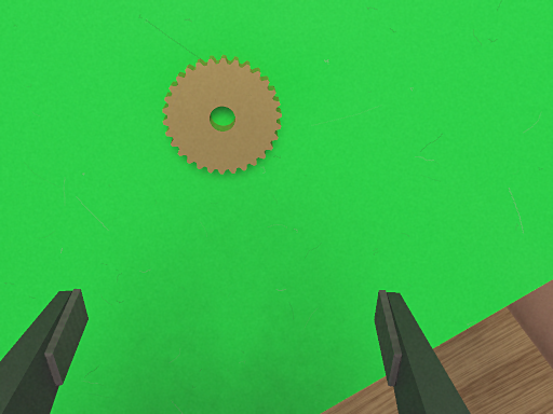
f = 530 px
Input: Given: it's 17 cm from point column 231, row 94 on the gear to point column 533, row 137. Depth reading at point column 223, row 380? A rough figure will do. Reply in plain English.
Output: It's 36 cm away.
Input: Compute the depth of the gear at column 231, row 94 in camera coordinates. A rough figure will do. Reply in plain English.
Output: It's 27 cm away.
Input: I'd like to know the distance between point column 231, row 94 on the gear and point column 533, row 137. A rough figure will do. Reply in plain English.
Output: 17 cm
